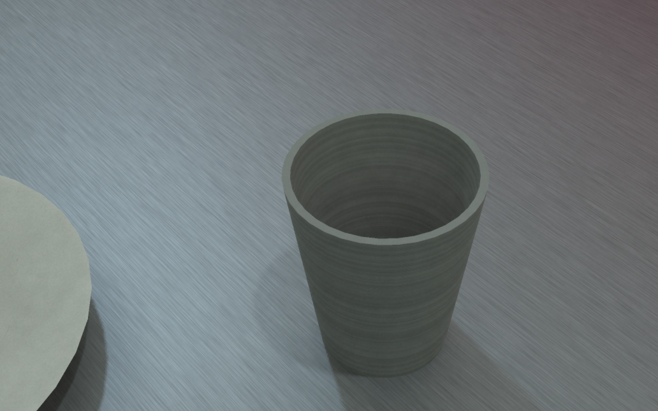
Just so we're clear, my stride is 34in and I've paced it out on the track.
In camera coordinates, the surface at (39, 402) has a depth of 15in.
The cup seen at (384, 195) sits 16in from the camera.
